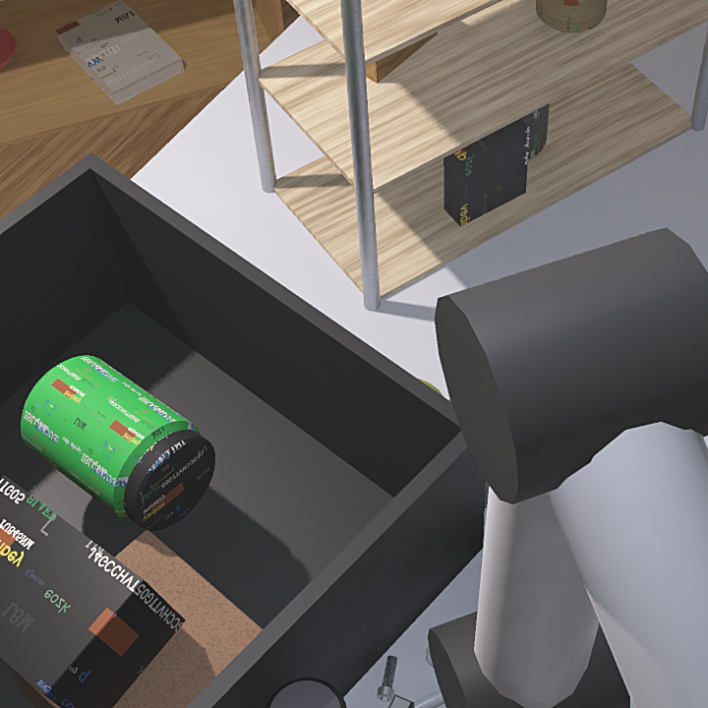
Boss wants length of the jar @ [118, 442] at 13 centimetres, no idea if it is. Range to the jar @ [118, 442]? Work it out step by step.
Actual span ≈ 14.5 cm
Edge pixels: (34, 385), (199, 500)
Span in pixels = sqrt((199 - 34)^2 + (500 - 385)^2) = 201 px
Focal length ≈ 1460 px
Depth = focal length * actual span / span in pixels = 1460 * 14.5 / 201 = 105.3 cm
